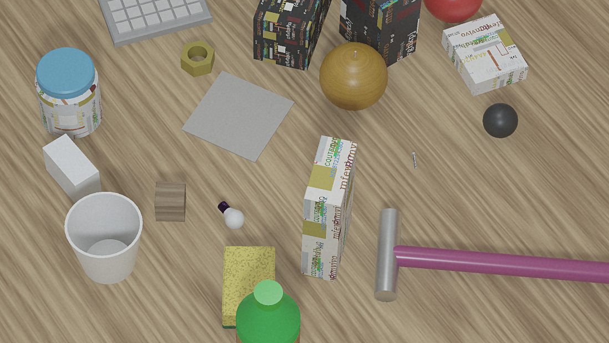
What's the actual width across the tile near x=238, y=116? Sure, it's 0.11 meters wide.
0.11 meters wide.
